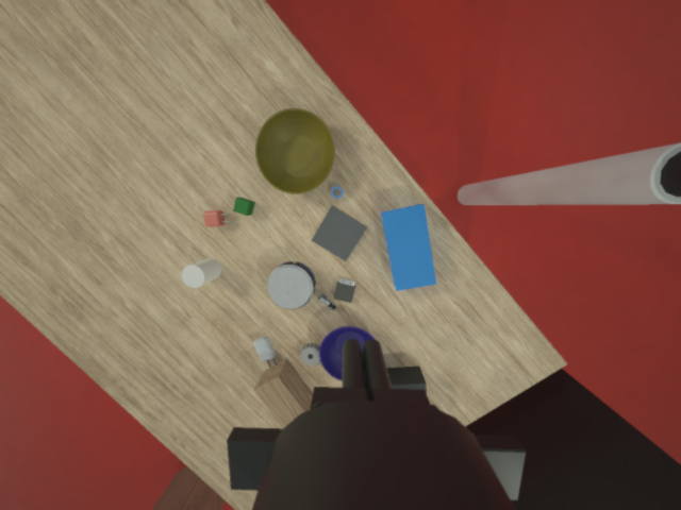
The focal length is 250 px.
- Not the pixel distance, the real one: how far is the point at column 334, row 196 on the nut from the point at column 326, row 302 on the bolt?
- around 19.4 centimeters
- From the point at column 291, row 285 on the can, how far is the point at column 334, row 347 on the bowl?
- around 15.8 centimeters
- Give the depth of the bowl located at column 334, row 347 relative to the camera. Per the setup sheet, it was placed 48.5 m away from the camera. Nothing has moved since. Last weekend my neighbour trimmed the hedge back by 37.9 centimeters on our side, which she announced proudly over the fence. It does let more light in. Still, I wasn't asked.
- Roughly 48.5 centimeters. The 48.5 m figure must have the wrong number or unit.
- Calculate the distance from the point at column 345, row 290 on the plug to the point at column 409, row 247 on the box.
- around 13.9 centimeters
